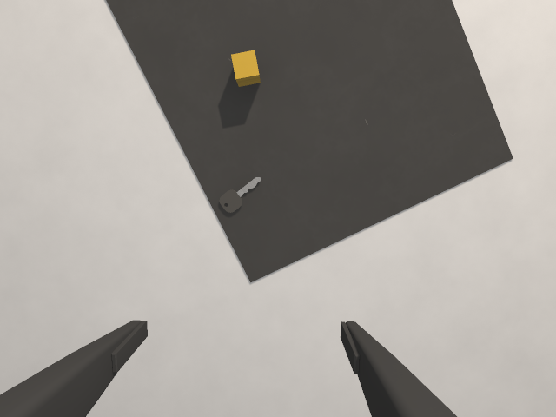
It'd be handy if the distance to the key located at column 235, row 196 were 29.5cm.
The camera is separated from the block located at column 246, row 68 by 27cm.
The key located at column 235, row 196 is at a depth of 30.2cm.
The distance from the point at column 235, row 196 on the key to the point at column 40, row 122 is 21.6cm.
